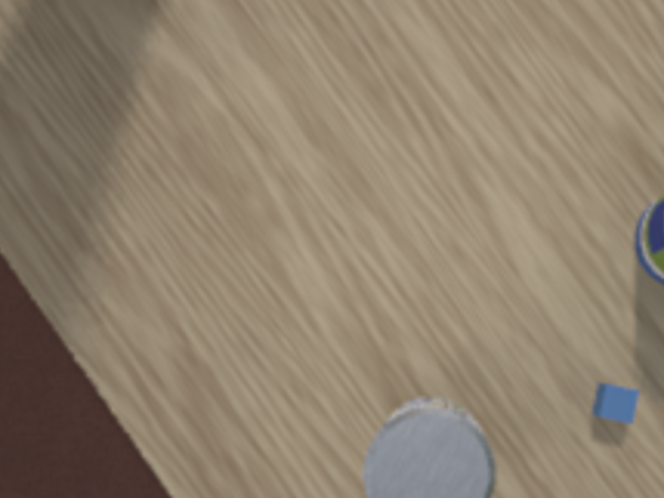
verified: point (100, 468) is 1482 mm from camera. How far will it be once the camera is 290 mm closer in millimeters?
1192 mm

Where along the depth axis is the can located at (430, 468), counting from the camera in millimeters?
Approximately 377 mm

